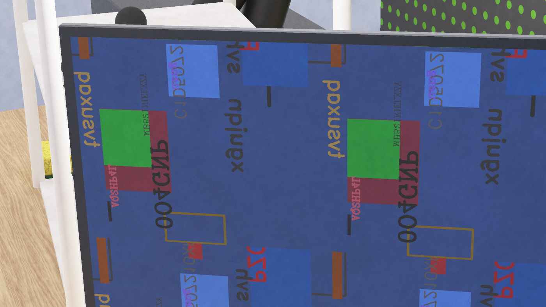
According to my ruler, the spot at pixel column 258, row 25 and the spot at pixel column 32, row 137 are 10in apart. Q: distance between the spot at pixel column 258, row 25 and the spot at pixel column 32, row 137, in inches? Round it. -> 10
